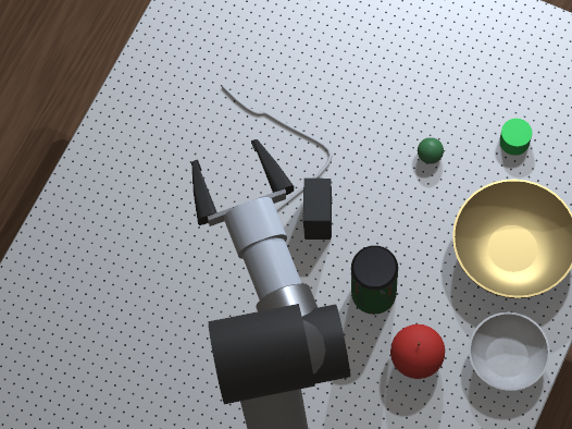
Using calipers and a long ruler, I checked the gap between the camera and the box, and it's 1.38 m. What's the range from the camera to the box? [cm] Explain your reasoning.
Distance ≈ 138.0 cm (your figure)
No estimate is needed, so the answer is 138.0 cm.
